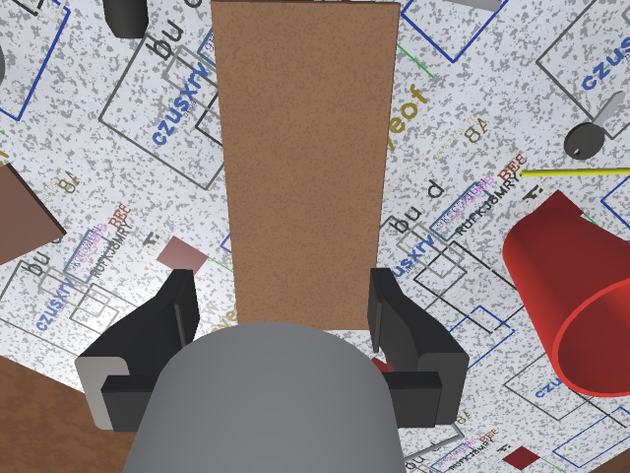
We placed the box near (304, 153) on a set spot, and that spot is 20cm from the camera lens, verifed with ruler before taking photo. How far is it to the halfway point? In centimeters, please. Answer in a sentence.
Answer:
It works out to 10 cm.
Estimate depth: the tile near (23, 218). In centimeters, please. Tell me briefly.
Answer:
23.2 cm from the camera.
